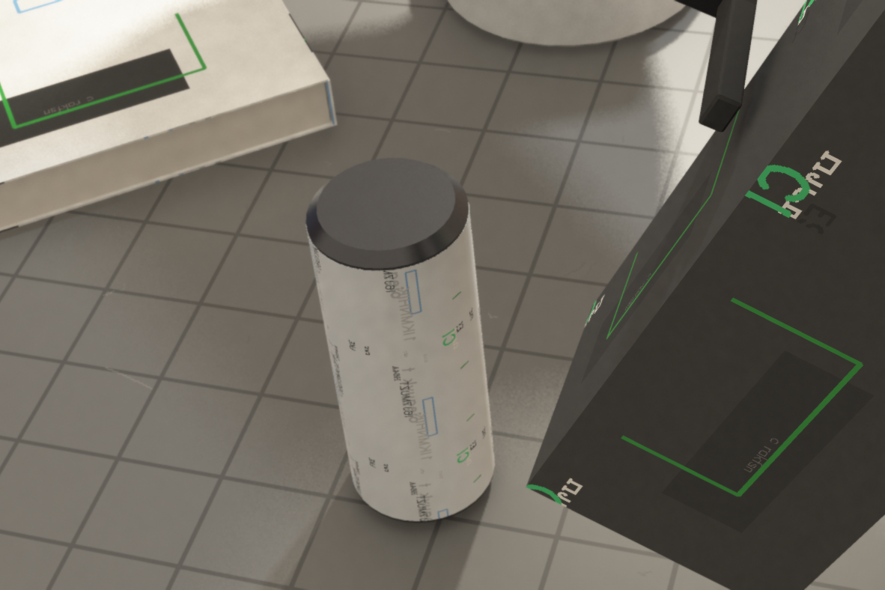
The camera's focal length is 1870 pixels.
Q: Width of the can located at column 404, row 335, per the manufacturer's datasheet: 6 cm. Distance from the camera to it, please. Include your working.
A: Physical size = 6.0 cm (as stated)
Endpoints: (330, 353), (481, 326)
Apparent size = √((481 - 330)² + (353 - 326)²) = 153 px
Depth = focal length · physical size / apparent size = 1870 · 6.0 / 153 = 73.3 cm
